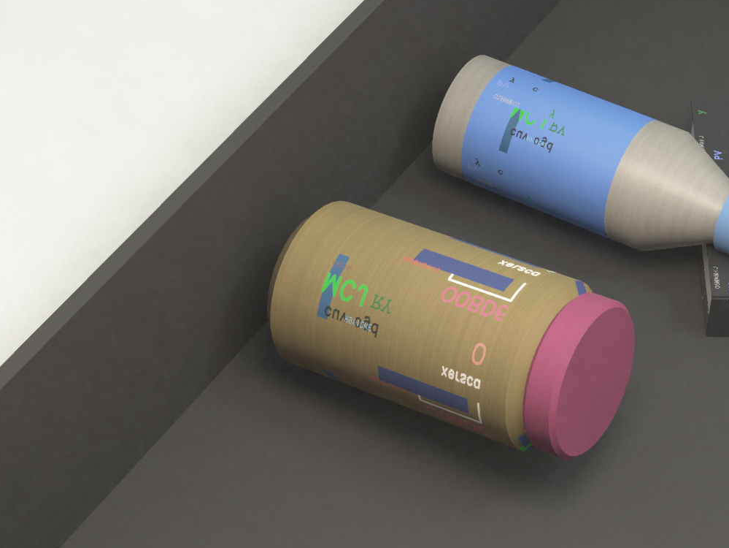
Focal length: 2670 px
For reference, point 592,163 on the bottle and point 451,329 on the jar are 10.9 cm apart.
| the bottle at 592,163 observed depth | 91.6 cm. |
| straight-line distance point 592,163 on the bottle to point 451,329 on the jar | 10.9 cm. |
